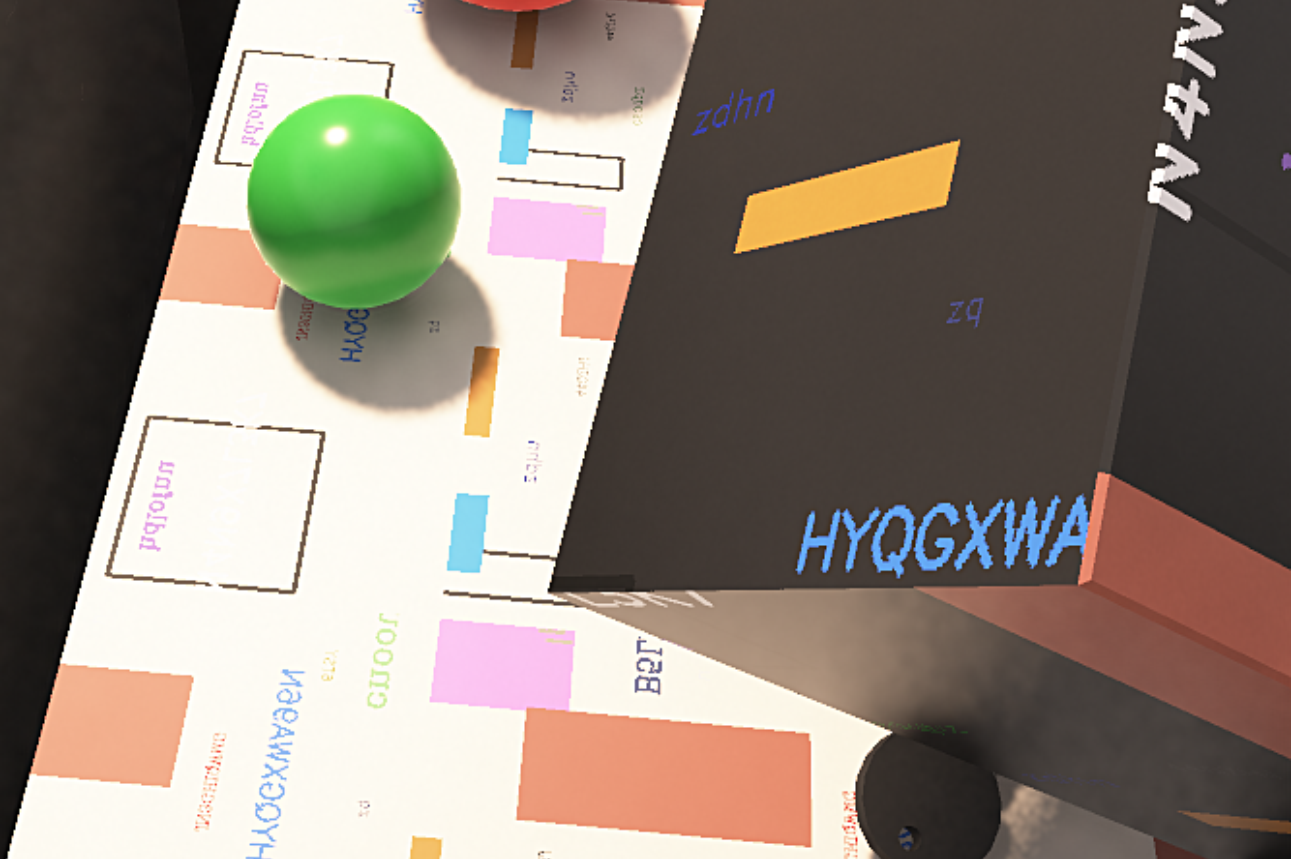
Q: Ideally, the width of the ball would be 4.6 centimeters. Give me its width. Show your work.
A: Depth ≈ 39.2 cm
Opposite edges: (246, 201), (459, 201)
Span in pixels = 459 − 246 = 213 px
Focal length ≈ 2010 px
Real span = depth × span in pixels ÷ focal length = 39.2 × 213 ÷ 2010 = 4.2 cm
